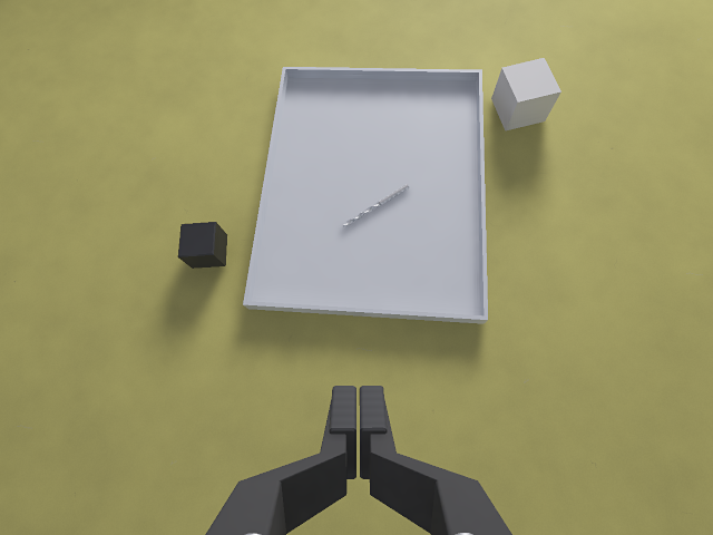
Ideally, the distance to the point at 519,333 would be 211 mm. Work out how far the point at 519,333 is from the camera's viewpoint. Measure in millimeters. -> 287 mm
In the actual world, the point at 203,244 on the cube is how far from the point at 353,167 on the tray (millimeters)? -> 128 mm
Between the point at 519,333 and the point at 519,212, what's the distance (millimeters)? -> 92 mm
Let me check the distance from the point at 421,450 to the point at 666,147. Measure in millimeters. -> 295 mm
